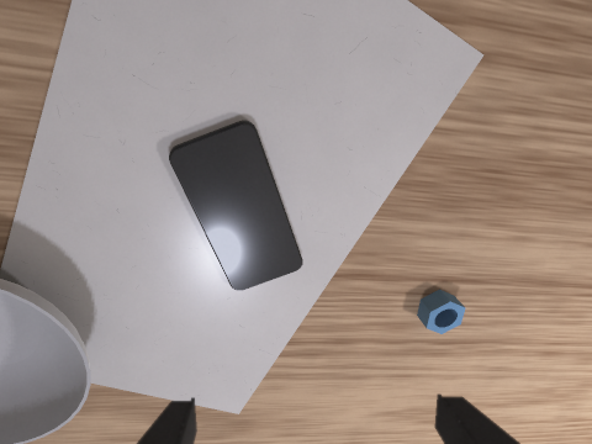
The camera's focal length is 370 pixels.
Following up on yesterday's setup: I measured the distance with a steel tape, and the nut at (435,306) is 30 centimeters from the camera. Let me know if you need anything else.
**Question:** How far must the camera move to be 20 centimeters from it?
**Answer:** 10 centimeters

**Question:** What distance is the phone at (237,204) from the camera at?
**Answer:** About 23.1 centimeters

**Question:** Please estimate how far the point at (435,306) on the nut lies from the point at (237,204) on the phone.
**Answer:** About 17.8 centimeters

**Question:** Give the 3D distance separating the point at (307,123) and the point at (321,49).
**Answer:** About 4.1 centimeters

